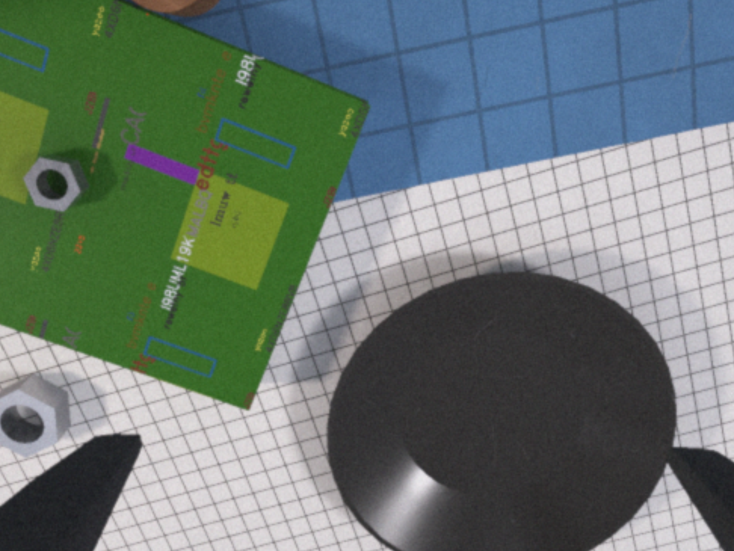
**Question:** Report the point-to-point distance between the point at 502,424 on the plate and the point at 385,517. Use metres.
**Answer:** 0.074 meters

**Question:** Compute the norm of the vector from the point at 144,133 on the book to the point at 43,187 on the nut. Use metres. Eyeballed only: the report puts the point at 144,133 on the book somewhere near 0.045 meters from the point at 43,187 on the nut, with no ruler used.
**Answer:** 0.046 meters

